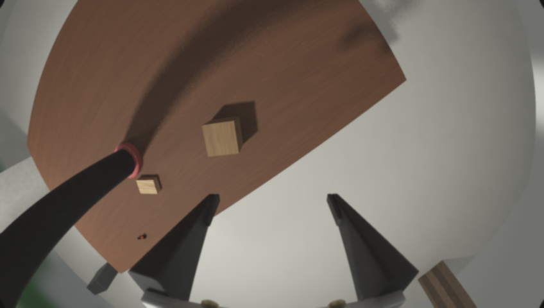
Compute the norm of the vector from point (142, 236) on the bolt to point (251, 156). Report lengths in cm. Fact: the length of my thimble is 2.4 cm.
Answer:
45.1 cm.
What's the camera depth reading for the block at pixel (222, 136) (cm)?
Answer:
32.8 cm.
